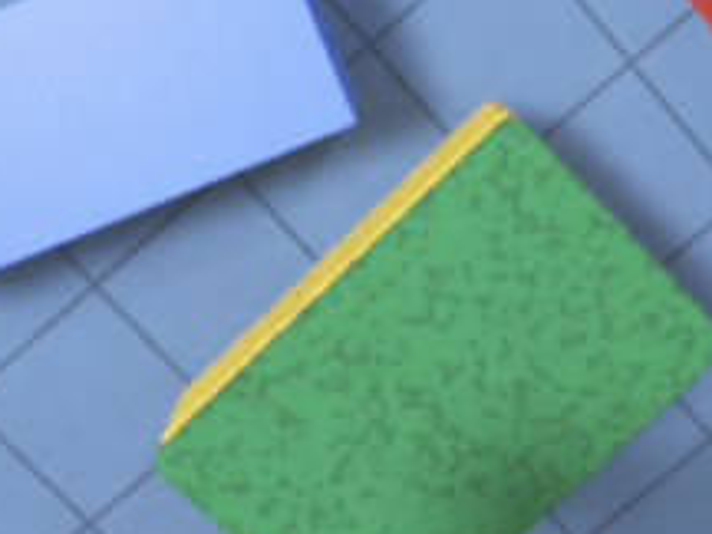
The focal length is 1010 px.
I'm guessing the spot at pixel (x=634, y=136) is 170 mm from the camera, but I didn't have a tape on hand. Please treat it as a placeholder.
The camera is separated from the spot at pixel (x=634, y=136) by 250 mm.
